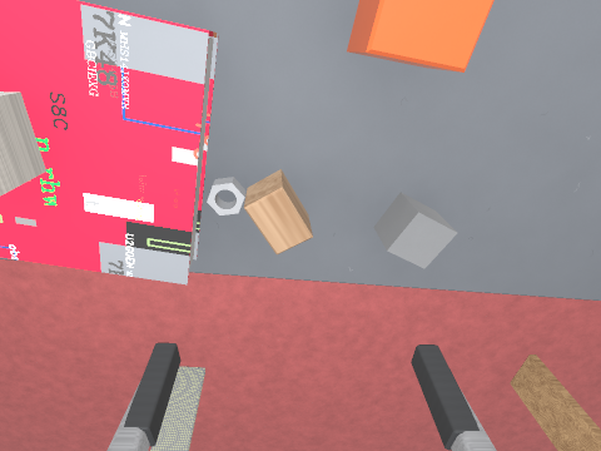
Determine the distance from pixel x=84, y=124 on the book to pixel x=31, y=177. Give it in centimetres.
3.4 cm

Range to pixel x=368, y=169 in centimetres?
19 cm

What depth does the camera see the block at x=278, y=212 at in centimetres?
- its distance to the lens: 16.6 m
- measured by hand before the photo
That 16.6 m doesn't fit this picture. I'd estimate 16.6 cm.

